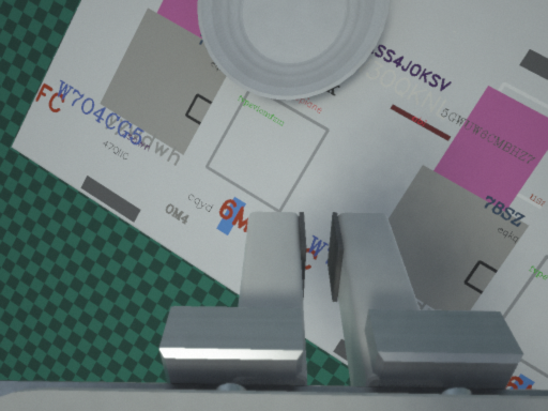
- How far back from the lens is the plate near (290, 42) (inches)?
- 13.2in
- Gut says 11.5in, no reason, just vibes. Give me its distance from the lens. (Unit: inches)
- 13.2in
